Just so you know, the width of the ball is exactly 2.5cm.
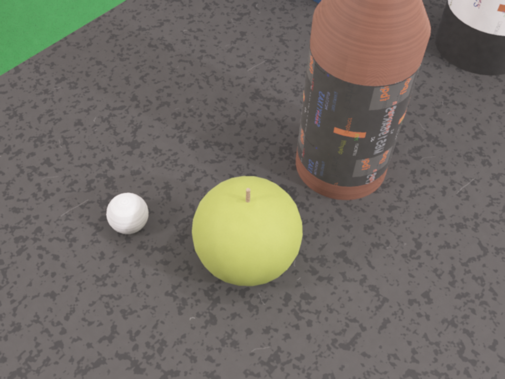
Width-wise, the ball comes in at 2.5cm.
